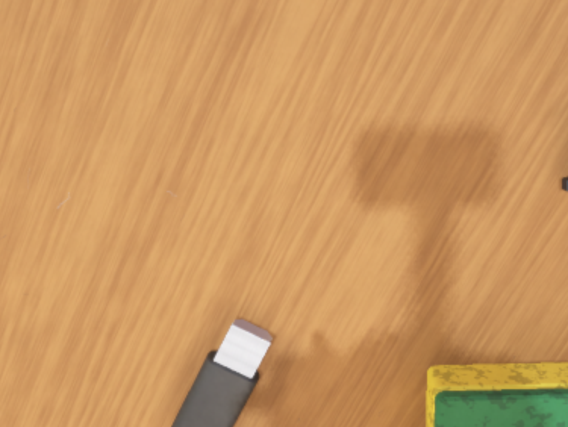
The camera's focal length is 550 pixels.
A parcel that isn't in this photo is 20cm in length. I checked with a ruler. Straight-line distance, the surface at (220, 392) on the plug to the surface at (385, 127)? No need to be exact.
The distance is about 11cm.

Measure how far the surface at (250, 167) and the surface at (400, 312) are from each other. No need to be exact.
About 8cm.

